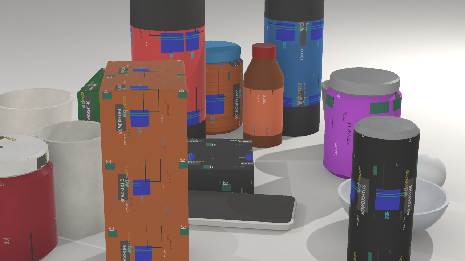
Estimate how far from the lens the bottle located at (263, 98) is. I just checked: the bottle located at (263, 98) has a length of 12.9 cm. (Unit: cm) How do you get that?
Actual span ≈ 12.9 cm (given)
Endpoints: (262, 147), (264, 43)
Span in the image = sqrt((264 - 262)^2 + (147 - 43)^2) = 104 px
Focal length ≈ 830 px
Depth = focal length * actual span / span in the image = 830 * 12.9 / 104 = 103.0 cm
